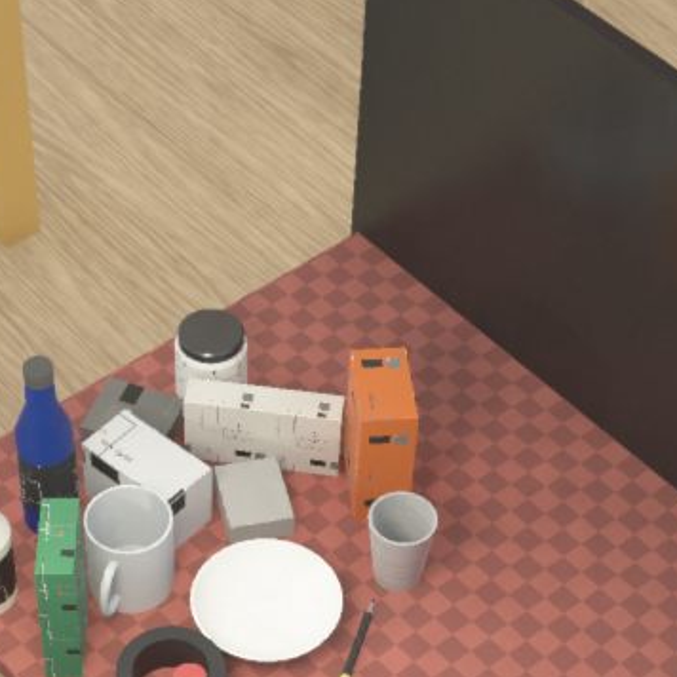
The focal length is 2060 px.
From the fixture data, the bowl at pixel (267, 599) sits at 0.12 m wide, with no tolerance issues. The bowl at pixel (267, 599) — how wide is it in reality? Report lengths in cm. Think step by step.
True size: about 12.0 cm (as stated)
Answer: 12.0 cm
